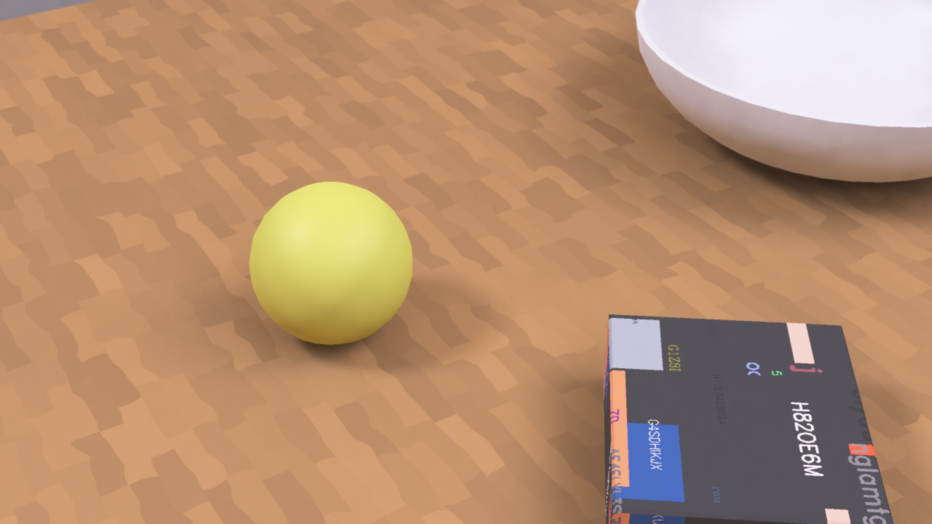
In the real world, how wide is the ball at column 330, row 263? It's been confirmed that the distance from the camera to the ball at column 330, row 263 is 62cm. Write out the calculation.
Depth = 62.0 cm (as stated)
Edges: (273, 321), (388, 206)
Apparent size = √((388 − 273)² + (321 − 206)²) = 163 px
Focal length ≈ 1320 px
Real size = depth × apparent size ÷ focal length = 62.0 × 163 ÷ 1320 = 7.7 cm
